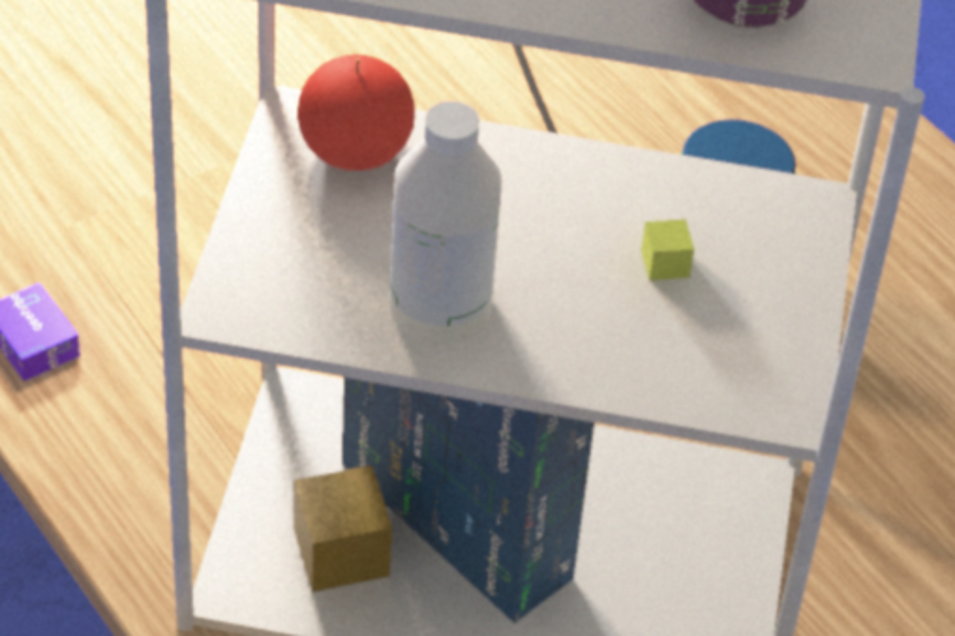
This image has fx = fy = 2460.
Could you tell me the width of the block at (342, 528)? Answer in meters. 0.06 metres
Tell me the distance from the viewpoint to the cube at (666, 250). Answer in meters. 1.45 metres
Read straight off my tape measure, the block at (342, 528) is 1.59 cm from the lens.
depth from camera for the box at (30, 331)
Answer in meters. 1.75 metres
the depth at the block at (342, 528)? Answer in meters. I think there's been a mix-up: it looks like 1.59 metres, not 1.59 cm.
